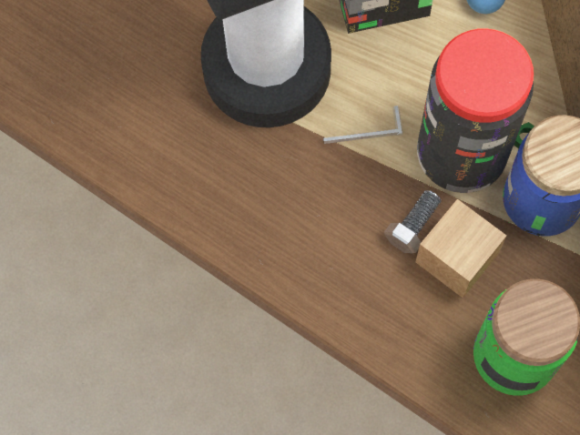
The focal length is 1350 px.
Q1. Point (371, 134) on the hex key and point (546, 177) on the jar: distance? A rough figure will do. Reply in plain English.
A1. 7 inches or so.

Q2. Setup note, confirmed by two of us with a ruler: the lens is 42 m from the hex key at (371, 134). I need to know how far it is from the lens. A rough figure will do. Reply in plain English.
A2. 42 m can't be right. It looks like about 42 inches.

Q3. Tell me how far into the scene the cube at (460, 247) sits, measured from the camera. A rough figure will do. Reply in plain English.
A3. Looks like 39 inches.

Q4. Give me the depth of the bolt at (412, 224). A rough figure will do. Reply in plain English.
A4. Looks like 40 inches.

